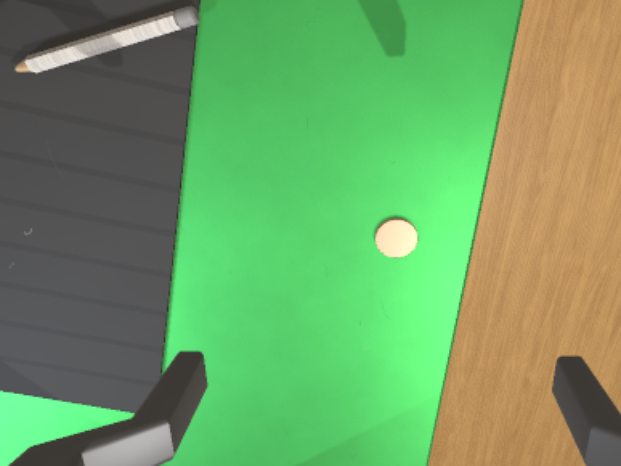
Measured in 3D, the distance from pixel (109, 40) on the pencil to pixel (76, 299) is 0.14 meters.
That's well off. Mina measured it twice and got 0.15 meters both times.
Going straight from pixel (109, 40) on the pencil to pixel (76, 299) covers 0.15 meters.
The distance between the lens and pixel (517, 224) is 1.099 meters.
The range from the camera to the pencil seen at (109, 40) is 0.227 meters.
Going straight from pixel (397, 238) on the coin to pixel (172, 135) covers 0.128 meters.
